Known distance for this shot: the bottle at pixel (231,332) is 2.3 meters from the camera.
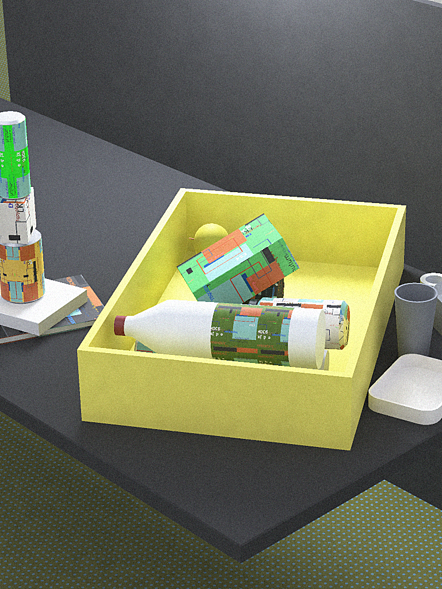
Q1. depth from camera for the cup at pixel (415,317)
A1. roughly 2.43 meters

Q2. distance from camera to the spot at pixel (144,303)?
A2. roughly 2.59 meters

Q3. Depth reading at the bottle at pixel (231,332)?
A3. 2.3 meters

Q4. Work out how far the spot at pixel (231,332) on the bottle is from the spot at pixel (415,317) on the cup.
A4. roughly 0.31 meters

